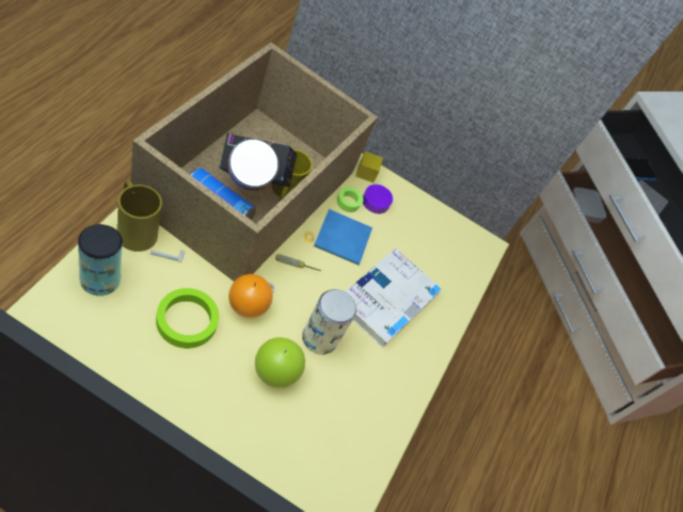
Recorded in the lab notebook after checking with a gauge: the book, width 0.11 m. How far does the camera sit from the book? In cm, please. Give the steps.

True size = 11.0 cm (as stated)
Edge pixels: (366, 273), (411, 319)
Apparent size = √((411 - 366)² + (319 - 273)²) = 64 px
Focal length ≈ 710 px
Distance from the camera = focal length · true size / apparent size = 710 · 11.0 / 64 = 122.0 cm
